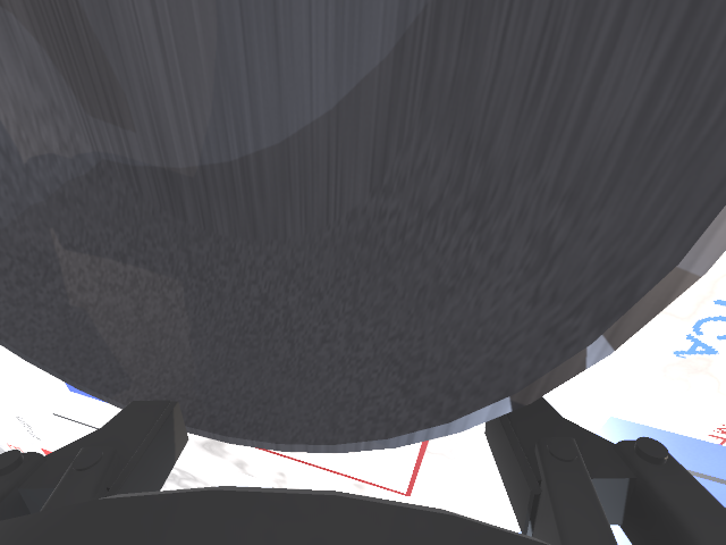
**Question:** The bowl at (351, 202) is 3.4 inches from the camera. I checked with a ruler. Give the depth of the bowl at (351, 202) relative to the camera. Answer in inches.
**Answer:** 3.4 inches

